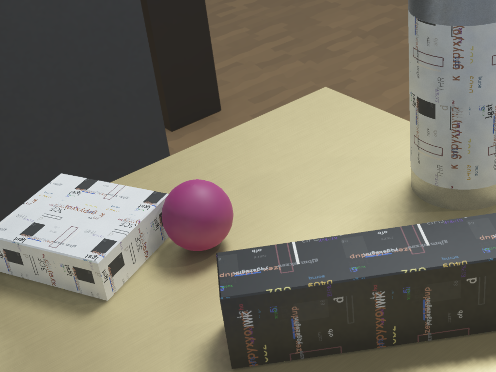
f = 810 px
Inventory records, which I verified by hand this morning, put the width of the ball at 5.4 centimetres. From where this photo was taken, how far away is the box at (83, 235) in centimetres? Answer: 60.9 centimetres.
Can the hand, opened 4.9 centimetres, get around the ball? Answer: Nope.
